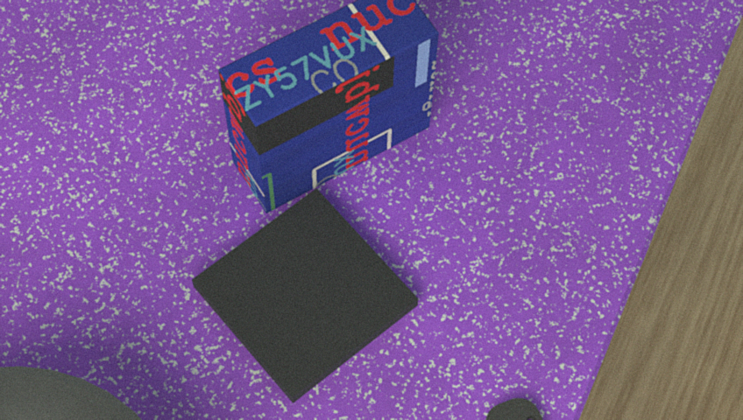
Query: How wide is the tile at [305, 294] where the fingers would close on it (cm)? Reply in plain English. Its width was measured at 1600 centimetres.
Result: It looks closer to 6.6 centimetres, so I'd double-check that 1600 centimetres.
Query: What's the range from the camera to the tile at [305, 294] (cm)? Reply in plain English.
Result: That's 57.5 centimetres.
